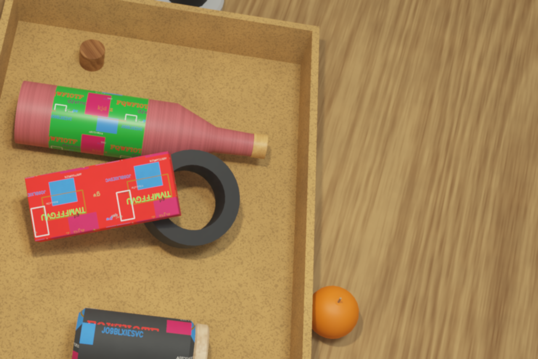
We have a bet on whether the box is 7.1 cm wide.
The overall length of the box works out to 16.4 cm.
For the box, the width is 7.4 cm.
